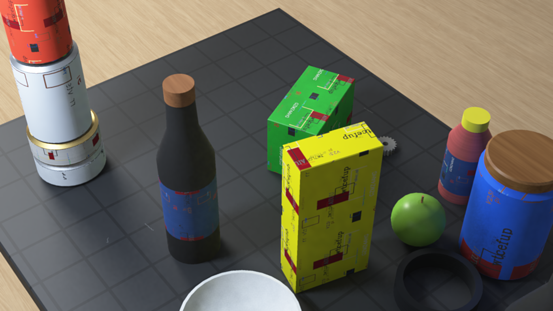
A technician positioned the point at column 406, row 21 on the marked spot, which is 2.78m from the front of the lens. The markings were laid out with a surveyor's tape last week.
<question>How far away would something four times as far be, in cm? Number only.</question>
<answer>1112</answer>
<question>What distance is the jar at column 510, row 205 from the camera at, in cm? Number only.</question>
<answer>84.6</answer>
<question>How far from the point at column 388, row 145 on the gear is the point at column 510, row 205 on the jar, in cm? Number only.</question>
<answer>27.6</answer>
